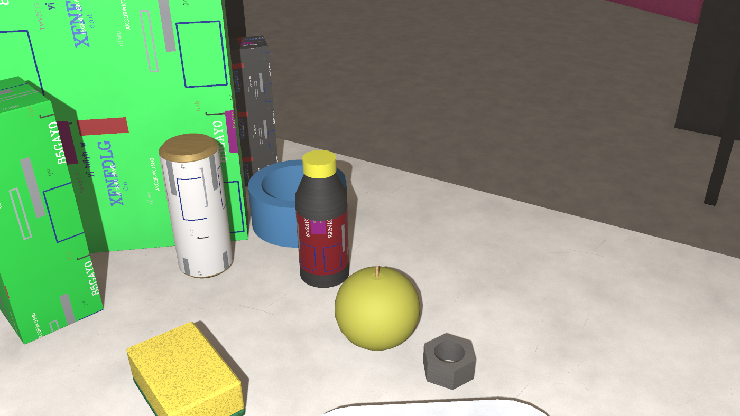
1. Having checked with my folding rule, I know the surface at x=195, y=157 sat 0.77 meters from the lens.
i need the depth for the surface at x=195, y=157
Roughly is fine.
0.77 meters
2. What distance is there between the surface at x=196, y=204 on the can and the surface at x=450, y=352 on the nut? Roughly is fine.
about 0.31 meters
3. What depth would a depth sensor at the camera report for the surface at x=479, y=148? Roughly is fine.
about 3.18 meters
